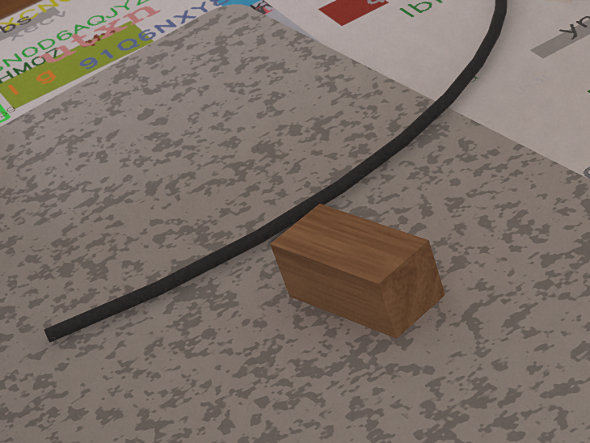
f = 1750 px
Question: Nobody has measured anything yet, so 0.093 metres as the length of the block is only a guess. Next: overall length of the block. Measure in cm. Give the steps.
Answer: Distance from the camera ≈ 59.0 cm
Edge pixels: (279, 237), (439, 299)
Apparent size = √((439 − 279)² + (299 − 237)²) = 172 px
Actual size = distance from the camera × apparent size / focal length = 59.0 × 172 / 1750 = 5.8 cm
